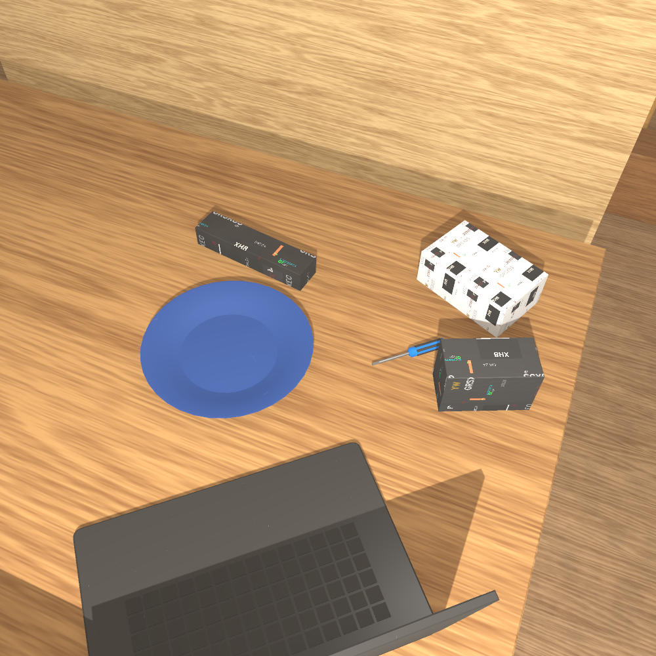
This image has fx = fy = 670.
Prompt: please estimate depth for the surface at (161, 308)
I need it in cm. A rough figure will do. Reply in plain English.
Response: It's 97 cm away.

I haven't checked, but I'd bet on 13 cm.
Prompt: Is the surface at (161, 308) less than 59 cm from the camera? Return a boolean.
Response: False

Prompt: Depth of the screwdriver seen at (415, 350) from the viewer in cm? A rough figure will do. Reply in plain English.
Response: I'd estimate 94 cm.

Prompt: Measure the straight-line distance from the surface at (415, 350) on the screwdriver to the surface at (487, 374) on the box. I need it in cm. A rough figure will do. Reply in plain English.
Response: ~13 cm

